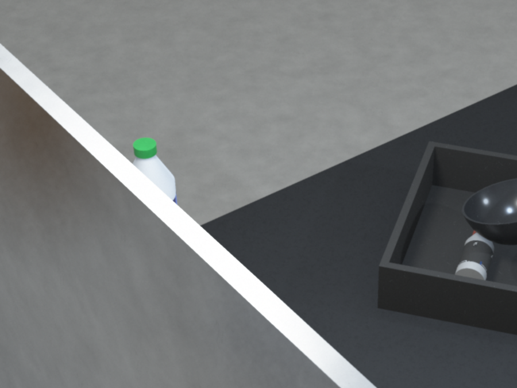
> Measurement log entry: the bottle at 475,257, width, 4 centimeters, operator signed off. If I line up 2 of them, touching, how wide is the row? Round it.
Going by the figure you gave, it's 8 centimeters.
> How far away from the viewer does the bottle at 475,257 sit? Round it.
It's 167 centimeters away.
